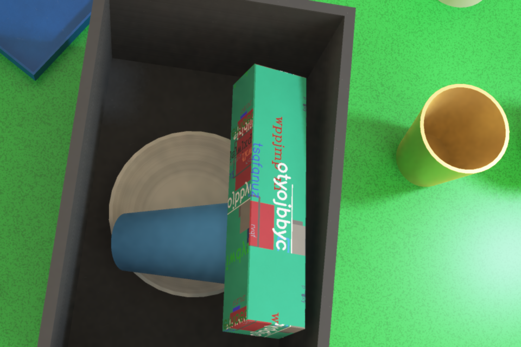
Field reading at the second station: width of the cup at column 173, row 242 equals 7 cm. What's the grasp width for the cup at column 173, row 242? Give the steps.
Physical size = 7.0 cm (your figure)
There's nothing to calculate: the width is 7.0 cm.
